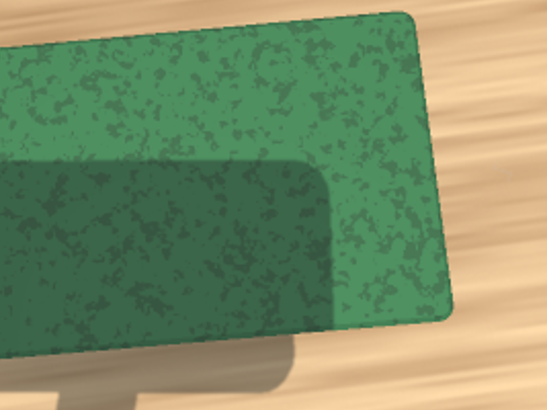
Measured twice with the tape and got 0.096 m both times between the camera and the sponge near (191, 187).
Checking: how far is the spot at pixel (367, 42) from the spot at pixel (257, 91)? I get 0.018 m.
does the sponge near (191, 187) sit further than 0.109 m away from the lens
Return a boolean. False
